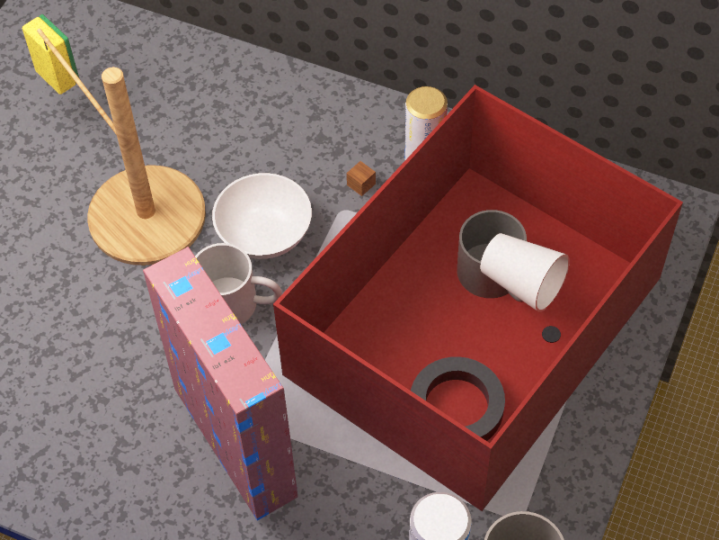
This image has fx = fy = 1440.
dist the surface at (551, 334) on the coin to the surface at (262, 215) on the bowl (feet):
1.4
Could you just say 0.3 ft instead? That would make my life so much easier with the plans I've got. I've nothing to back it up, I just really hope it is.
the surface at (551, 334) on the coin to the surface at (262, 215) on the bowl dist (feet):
1.4
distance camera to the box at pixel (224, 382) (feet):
4.8
